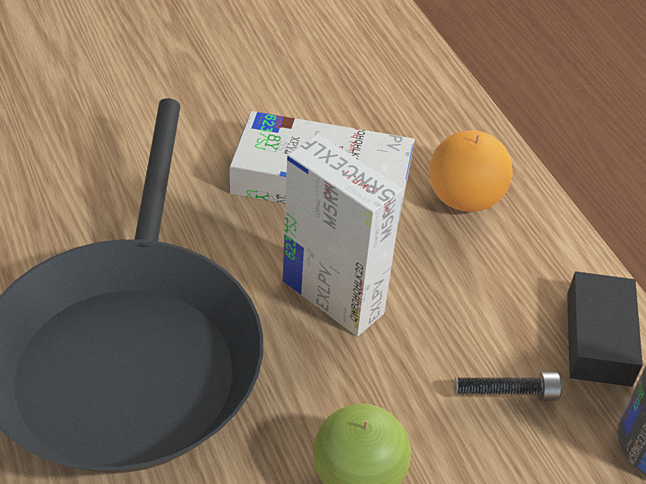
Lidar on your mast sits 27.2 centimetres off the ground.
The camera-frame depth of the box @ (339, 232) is 89.8 centimetres.
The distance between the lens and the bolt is 92.1 centimetres.
